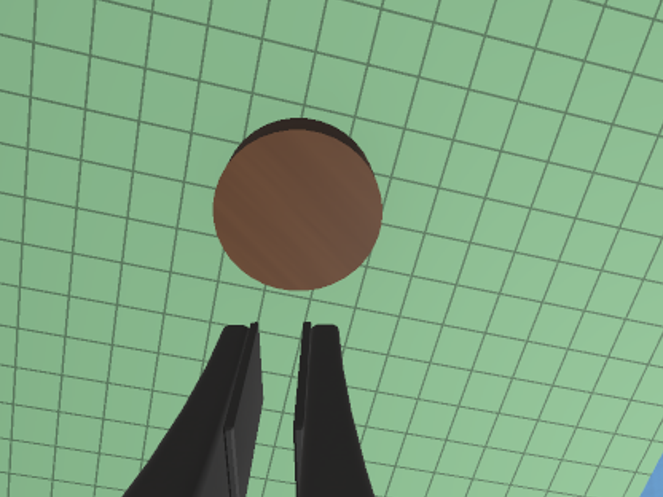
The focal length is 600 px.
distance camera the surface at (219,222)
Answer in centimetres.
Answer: around 17.2 cm
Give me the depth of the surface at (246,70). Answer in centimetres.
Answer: around 17.6 cm
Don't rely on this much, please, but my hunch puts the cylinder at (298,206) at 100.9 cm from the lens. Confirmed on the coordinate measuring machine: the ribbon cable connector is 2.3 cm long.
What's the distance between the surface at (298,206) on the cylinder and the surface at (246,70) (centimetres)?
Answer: around 4.4 cm
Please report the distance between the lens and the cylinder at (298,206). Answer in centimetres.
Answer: around 17.1 cm
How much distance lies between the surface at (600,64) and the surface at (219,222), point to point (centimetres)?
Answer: around 12.3 cm
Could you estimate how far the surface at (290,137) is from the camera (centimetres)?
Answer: around 16.3 cm
